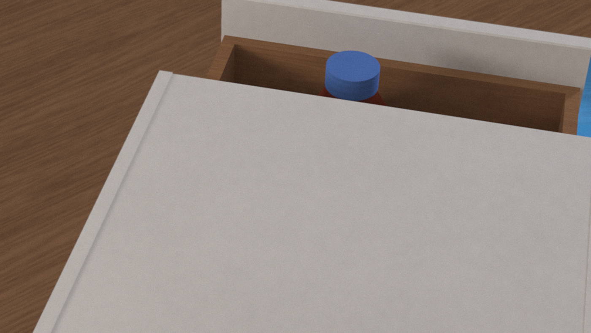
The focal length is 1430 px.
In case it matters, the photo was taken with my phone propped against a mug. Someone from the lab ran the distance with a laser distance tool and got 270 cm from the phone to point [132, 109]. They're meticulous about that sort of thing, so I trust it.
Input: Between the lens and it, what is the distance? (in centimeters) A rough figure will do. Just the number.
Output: 270
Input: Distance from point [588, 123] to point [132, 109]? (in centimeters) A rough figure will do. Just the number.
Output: 155
